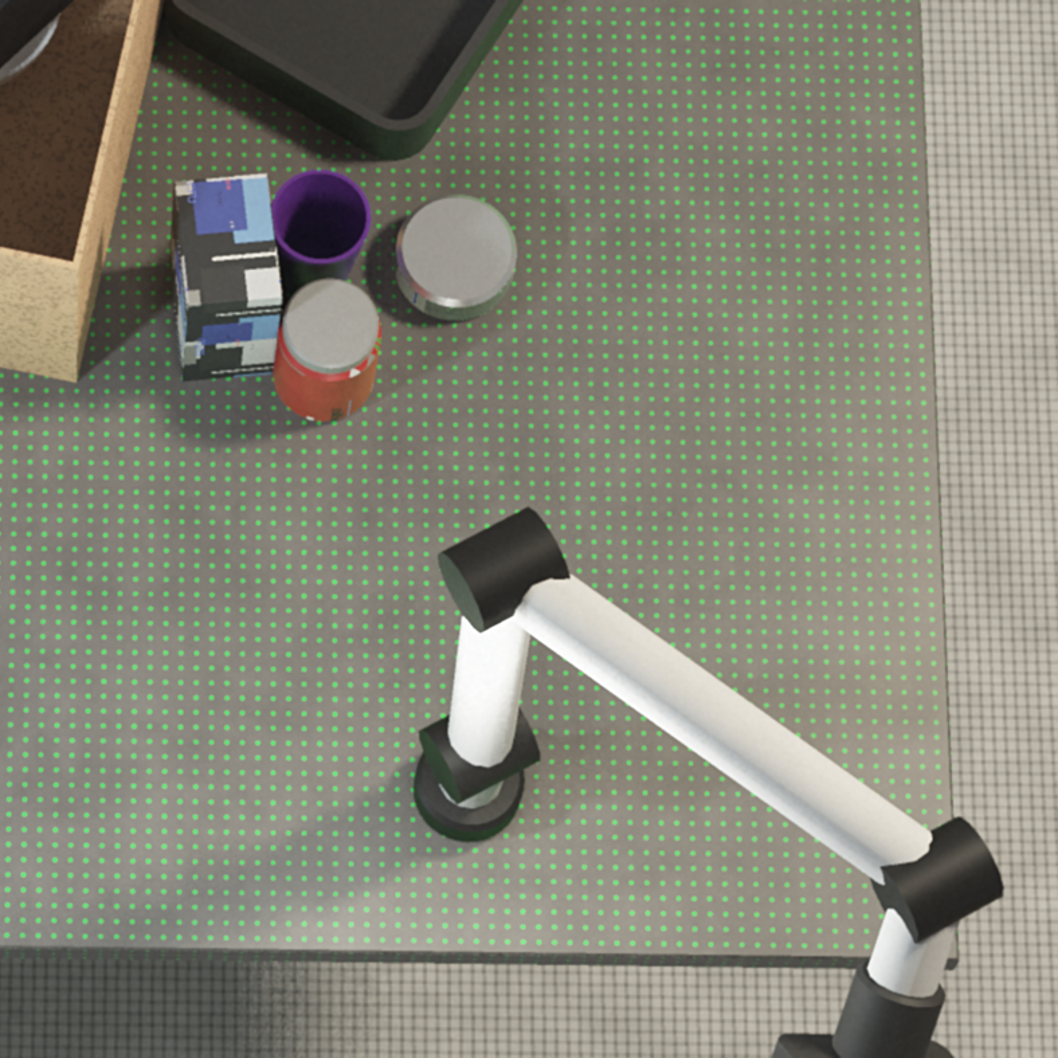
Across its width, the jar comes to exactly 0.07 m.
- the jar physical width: 0.07 m
